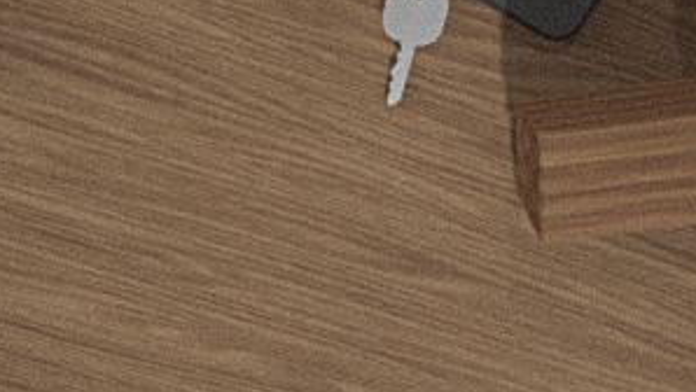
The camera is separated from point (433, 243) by 0.303 m.
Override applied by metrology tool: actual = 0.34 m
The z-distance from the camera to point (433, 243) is 0.34 m.
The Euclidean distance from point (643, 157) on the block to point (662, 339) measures 0.134 m.
